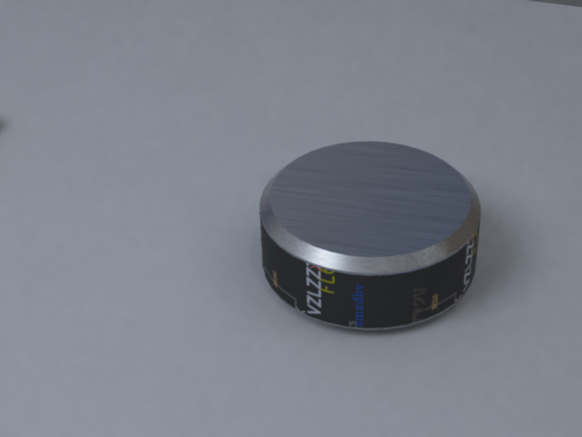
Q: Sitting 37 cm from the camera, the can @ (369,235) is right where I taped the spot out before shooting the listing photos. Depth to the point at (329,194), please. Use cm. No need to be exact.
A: 39 cm
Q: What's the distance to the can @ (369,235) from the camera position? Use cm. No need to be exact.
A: 37 cm
